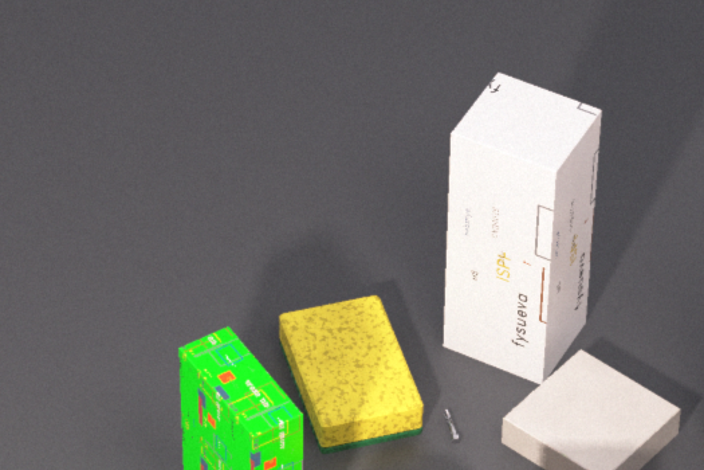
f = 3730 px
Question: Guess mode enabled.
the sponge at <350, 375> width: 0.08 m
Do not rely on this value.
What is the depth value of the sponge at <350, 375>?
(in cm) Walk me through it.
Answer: Real size ≈ 7.8 cm
Endpoints: (299, 393), (402, 354)
Apparent size = sqrt((402 - 299)^2 + (393 - 354)^2) = 110 px
Distance from the camera = focal length * real size / apparent size = 3730 * 7.8 / 110 = 264.5 cm
